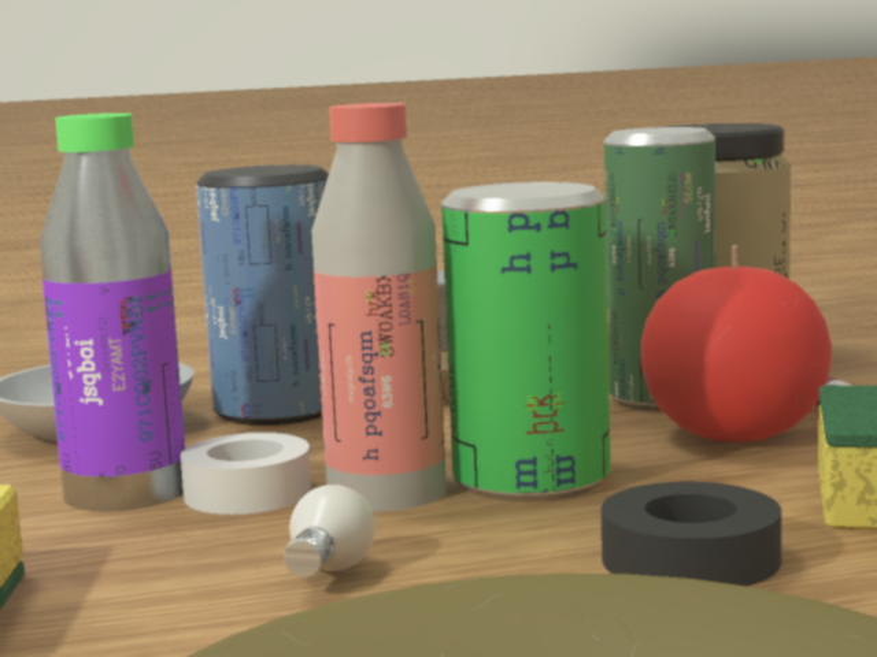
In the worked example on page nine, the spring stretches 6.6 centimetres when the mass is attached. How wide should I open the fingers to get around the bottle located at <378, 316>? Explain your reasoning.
Depth ≈ 59.6 cm
Opposite edges: (317, 310), (437, 304)
Apparent size = √((437 − 317)² + (310 − 304)²) = 120 px
Focal length ≈ 1510 px
Real size = depth × apparent size / focal length = 59.6 × 120 / 1510 = 4.7 cm
